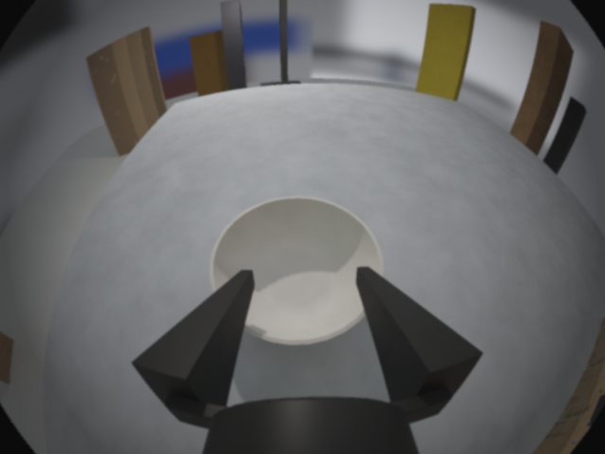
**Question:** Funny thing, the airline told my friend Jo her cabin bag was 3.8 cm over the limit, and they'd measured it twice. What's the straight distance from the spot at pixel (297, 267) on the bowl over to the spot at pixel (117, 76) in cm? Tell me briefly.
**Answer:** Roughly 238.8 cm.

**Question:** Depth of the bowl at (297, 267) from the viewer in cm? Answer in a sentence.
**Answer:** I'd say 20 cm.

